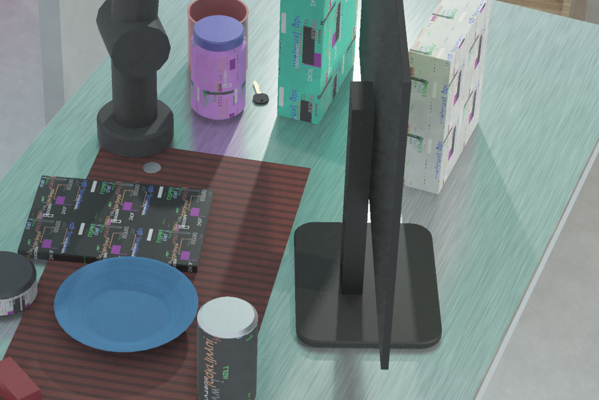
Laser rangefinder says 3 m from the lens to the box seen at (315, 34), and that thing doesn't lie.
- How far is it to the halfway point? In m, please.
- That comes to 1.5 m.
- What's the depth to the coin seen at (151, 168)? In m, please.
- 3 m.
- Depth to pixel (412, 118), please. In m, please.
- That's 2.91 m.
